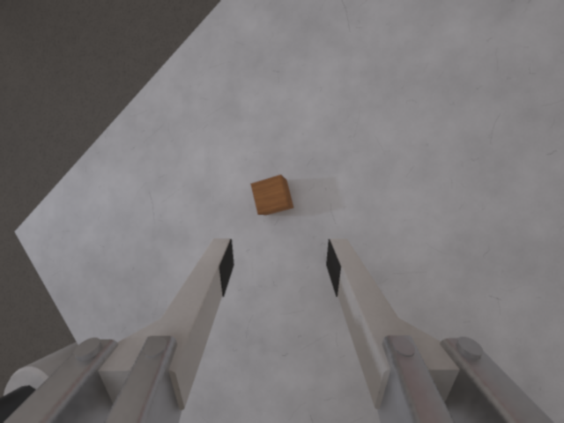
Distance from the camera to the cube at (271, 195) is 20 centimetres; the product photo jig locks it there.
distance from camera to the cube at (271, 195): 20 centimetres
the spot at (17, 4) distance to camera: 125.6 centimetres
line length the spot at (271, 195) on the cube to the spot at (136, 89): 123 centimetres
